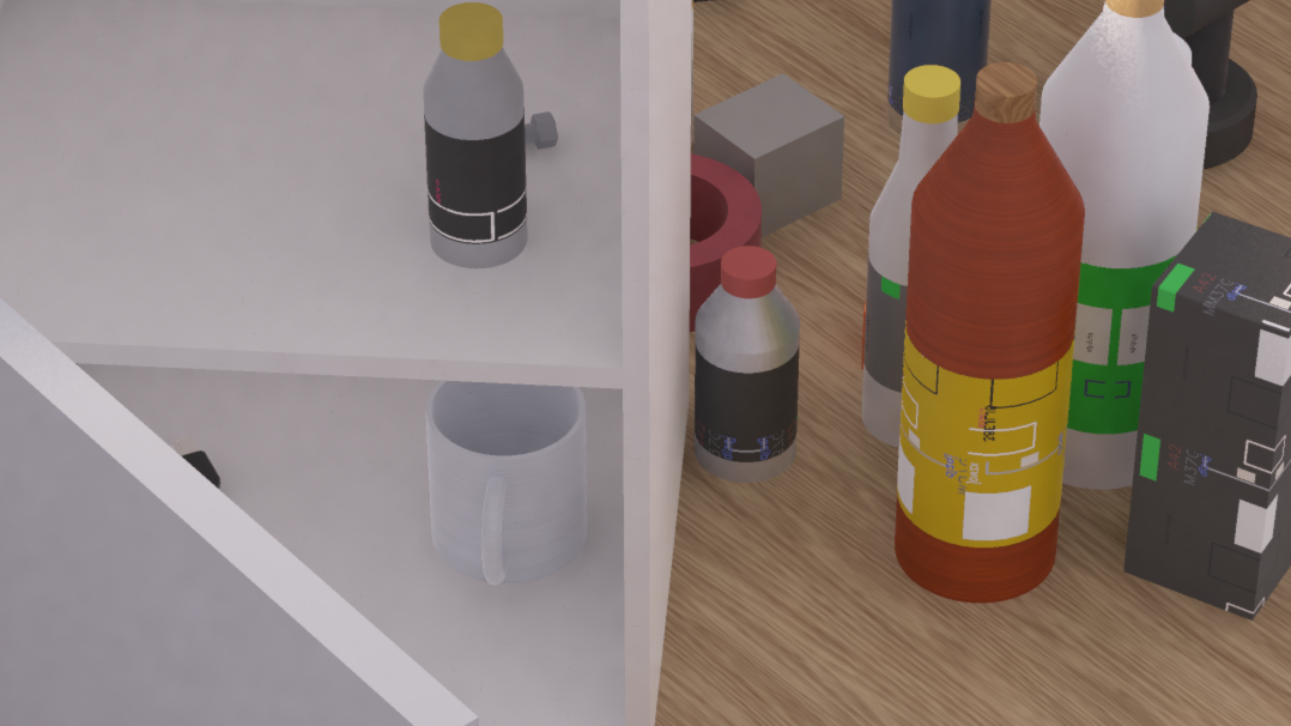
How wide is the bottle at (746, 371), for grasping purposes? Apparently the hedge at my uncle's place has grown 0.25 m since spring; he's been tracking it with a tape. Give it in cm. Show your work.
Distance from the camera ~ 212.9 cm
Endpoints: (695, 364), (798, 364)
Span in pixels = 798 - 695 = 103 px
Focal length ~ 3900 px
Physical span = distance from the camera * span in pixels / focal length = 212.9 * 103 / 3900 = 5.6 cm
